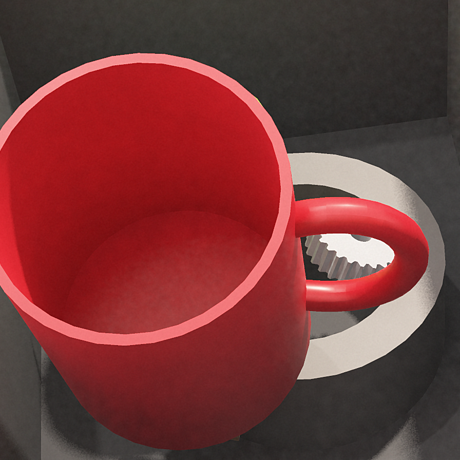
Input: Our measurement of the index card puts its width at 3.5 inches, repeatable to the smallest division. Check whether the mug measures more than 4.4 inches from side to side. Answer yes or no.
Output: No
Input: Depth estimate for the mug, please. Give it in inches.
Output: Around 19.5 inches
